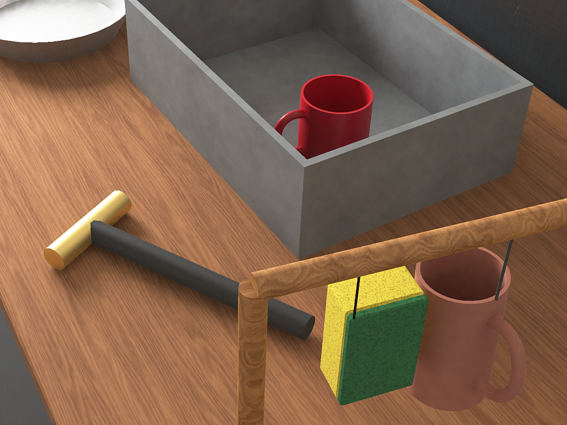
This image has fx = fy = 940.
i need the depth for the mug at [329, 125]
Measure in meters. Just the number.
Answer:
1.03
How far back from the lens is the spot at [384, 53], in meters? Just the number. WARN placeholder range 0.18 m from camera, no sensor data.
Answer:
1.22
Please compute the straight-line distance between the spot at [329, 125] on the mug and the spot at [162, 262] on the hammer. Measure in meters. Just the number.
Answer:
0.25
